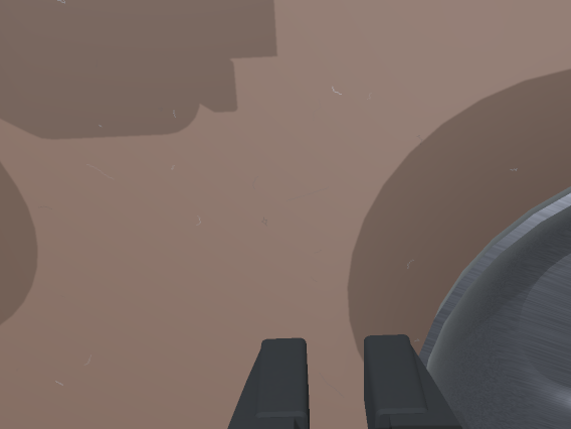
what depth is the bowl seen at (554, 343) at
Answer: 22.2 cm
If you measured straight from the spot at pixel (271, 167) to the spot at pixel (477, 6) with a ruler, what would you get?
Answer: 7.6 cm
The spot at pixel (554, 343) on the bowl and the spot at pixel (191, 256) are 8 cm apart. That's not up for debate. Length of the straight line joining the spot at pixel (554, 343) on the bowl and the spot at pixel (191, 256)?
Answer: 8 cm
